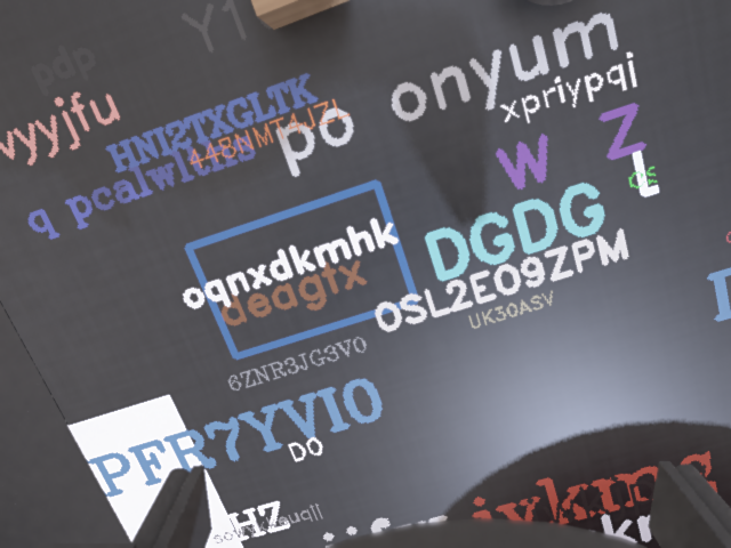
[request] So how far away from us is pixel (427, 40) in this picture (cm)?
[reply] Approx. 14.4 centimeters.
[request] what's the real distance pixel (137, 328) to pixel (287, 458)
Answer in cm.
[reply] Approx. 6.3 centimeters.
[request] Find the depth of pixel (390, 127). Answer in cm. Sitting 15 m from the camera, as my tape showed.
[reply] I think there's been a mix-up: it looks like 15 centimeters, not 15 m.
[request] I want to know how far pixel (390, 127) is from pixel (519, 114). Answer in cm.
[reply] Approx. 3.5 centimeters.
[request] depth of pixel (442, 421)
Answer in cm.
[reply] Approx. 17.5 centimeters.
